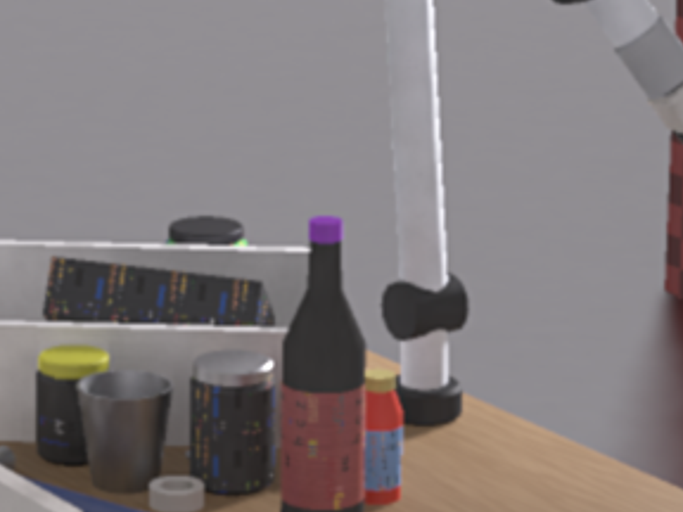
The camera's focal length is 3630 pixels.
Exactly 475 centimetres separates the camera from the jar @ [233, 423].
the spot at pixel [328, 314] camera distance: 453 centimetres
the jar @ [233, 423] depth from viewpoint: 475 centimetres
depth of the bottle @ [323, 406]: 454 centimetres
